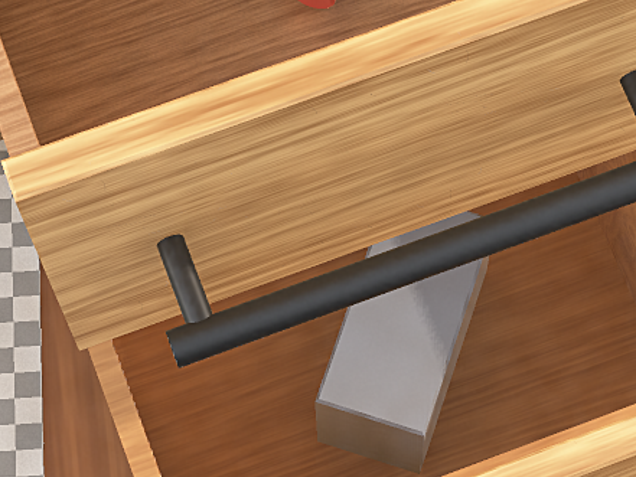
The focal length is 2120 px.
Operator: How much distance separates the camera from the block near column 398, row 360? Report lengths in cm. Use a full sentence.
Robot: The depth at the block near column 398, row 360 is 73.6cm.
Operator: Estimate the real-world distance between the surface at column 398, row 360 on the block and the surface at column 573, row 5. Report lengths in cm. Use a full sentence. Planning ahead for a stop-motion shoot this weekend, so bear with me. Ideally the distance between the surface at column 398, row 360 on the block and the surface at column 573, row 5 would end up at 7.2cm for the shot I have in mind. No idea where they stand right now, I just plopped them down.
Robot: Between the surface at column 398, row 360 on the block and the surface at column 573, row 5, the distance is 22.1cm.
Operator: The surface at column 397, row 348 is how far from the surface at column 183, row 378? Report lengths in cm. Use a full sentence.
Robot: The vector from the surface at column 183, row 378 to the surface at column 397, row 348 has a length of 9.8cm.
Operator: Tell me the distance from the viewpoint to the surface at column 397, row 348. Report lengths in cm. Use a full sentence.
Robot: The z-distance from the camera to the surface at column 397, row 348 is 73.8cm.
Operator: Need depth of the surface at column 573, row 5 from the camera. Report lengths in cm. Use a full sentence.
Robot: Seen from the camera, the surface at column 573, row 5 lies at a depth of 54.4cm.
